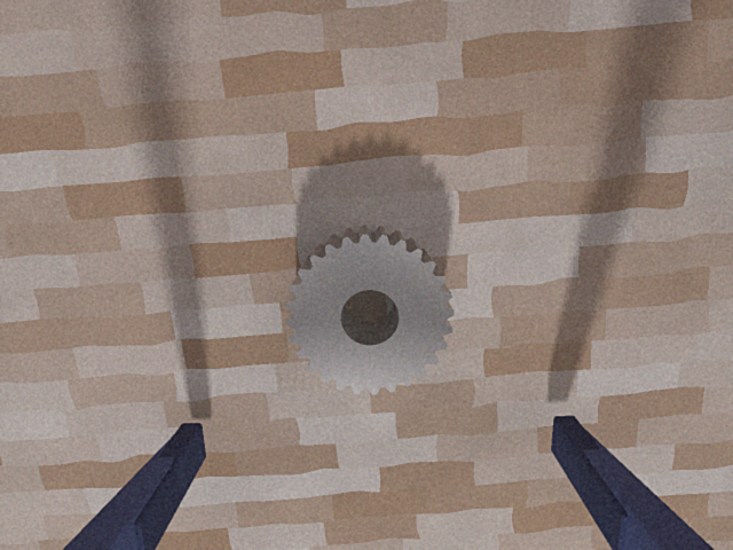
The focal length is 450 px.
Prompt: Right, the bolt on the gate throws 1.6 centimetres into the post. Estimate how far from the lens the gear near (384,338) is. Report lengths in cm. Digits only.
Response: 11.8

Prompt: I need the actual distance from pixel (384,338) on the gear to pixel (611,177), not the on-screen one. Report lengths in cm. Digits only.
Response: 7.6

